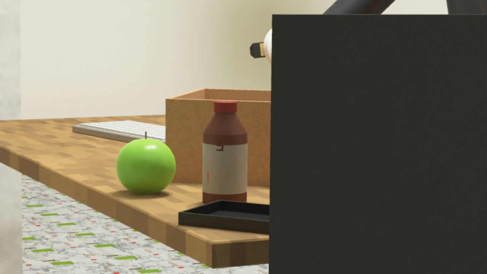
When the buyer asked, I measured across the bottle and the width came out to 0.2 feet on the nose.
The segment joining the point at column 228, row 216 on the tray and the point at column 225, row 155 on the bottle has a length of 0.4 feet.
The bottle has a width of 0.2 feet.
